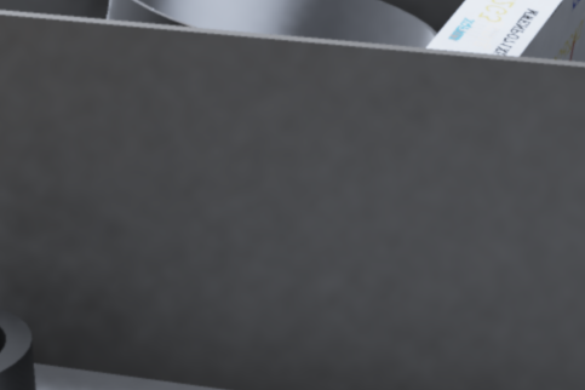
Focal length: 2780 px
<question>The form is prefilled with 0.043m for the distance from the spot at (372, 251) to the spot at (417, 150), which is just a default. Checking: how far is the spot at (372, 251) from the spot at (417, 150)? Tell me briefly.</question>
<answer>Around 0.054m, point to point.</answer>
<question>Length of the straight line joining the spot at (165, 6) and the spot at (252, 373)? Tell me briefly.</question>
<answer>approx 0.287m</answer>
